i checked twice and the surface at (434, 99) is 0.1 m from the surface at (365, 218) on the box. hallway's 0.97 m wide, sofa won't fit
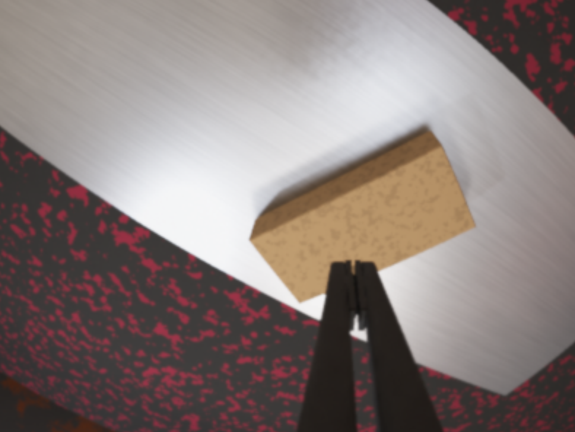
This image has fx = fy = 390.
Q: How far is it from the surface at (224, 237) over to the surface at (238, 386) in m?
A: I get 0.23 m.
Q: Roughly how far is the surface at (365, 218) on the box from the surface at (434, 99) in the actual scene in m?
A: It's 0.1 m.
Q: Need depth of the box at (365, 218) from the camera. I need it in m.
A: The depth is 0.28 m.
